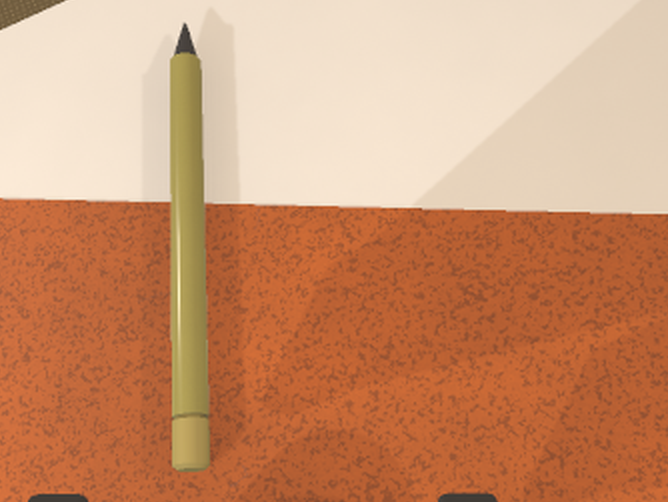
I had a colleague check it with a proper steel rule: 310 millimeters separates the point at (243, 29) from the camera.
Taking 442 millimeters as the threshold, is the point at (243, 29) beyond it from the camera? no
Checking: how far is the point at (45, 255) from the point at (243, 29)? 114 millimeters
